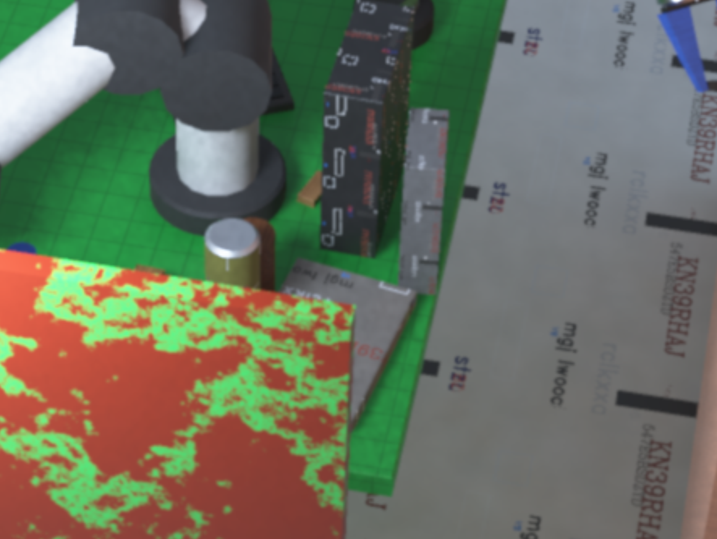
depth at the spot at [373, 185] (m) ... 2.8
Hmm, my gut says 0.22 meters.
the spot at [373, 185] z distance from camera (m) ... 2.8
